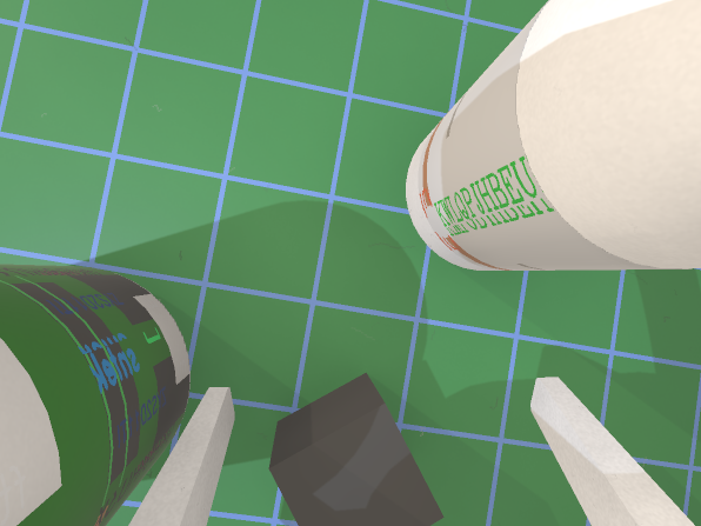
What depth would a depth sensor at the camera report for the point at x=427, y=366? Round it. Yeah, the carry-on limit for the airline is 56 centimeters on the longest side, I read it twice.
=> 13 centimeters
